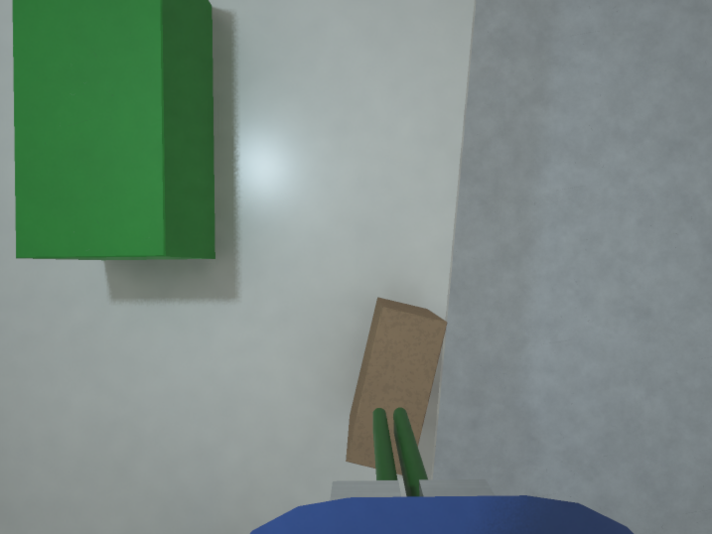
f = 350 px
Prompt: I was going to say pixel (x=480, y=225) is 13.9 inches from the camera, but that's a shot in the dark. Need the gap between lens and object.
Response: about 35.8 inches

